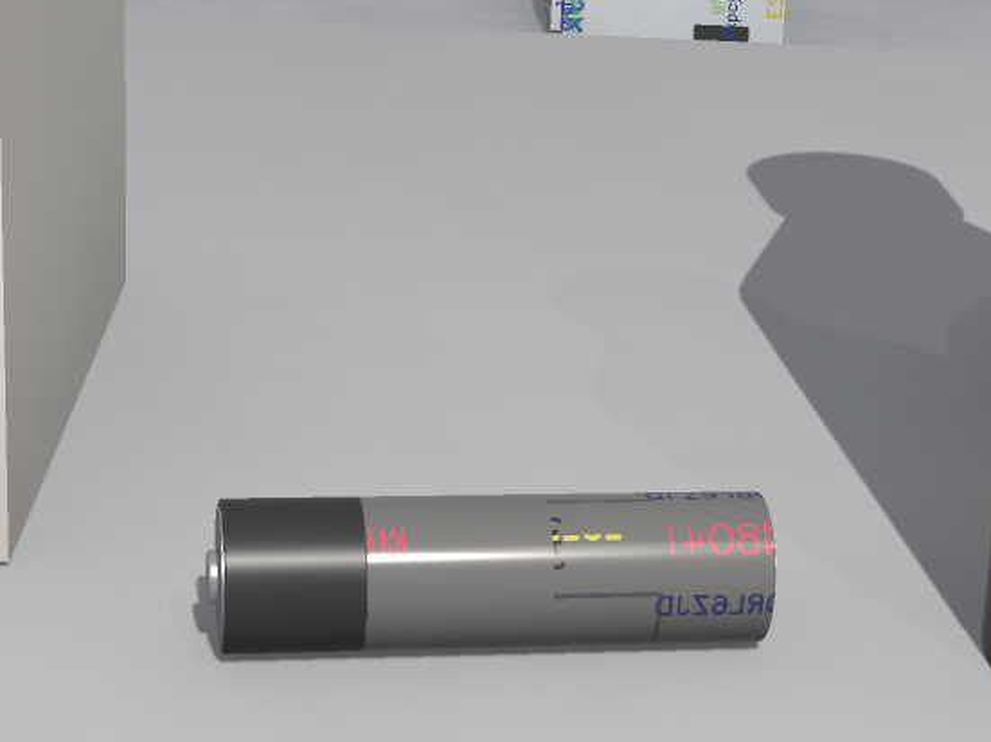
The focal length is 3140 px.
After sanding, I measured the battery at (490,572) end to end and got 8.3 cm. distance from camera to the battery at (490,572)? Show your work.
Physical size ≈ 8.3 cm (as stated)
Edge pixels: (205, 576), (774, 568)
Size in pixels = √((774 - 205)² + (576 - 568)²) = 569 px
Depth = focal length · physical size / size in pixels = 3140 · 8.3 / 569 = 45.8 cm
